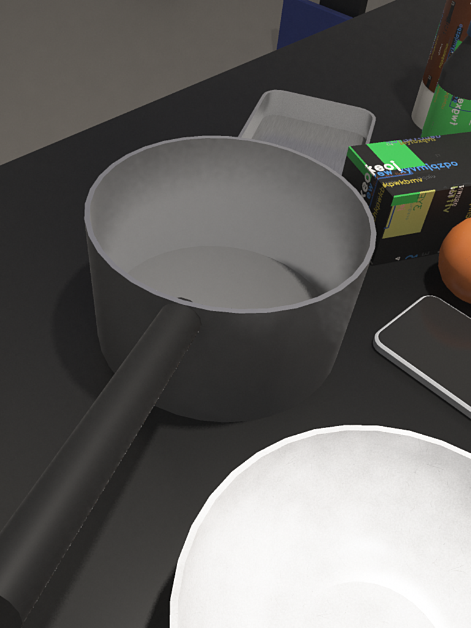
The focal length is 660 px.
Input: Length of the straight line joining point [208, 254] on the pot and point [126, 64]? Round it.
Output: 235 centimetres
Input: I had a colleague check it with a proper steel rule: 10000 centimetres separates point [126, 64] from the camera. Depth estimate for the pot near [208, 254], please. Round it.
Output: 50 centimetres
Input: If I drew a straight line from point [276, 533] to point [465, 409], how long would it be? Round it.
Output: 16 centimetres
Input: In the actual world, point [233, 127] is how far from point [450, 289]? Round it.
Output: 28 centimetres
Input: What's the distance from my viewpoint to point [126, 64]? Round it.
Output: It looks closer to 261 centimetres, so I'd double-check that 10000 centimetres.
